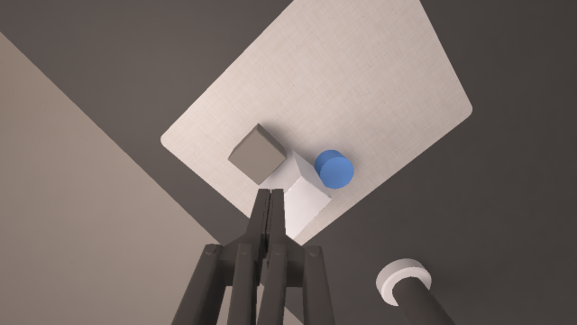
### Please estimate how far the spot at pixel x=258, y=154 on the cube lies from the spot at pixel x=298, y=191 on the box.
~2.5 in

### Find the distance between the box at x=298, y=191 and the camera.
It's about 7.5 in away.

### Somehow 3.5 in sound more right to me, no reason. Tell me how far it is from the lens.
Its depth is about 7.5 in.

